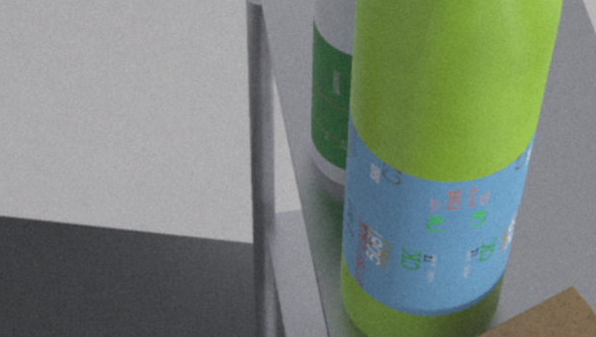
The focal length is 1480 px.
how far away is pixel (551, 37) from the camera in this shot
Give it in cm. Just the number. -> 62.1
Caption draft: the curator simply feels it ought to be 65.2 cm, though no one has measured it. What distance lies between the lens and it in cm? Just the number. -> 62.1
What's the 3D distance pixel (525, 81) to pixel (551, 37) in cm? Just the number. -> 2.2
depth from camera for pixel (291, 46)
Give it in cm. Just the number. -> 92.2
